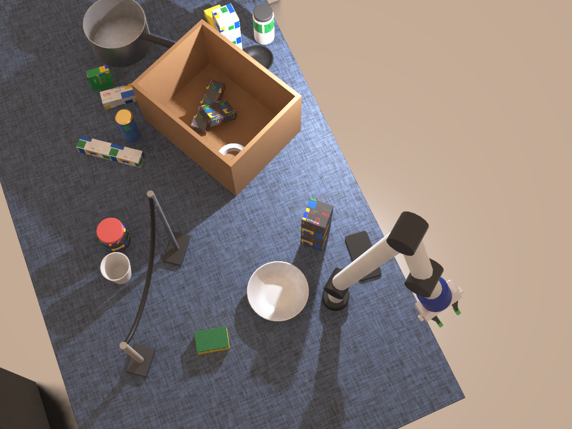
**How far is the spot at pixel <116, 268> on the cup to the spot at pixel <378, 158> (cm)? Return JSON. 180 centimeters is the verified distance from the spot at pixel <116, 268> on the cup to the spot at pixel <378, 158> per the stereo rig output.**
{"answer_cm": 180}

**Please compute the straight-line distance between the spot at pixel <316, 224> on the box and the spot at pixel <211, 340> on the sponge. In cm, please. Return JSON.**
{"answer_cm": 52}

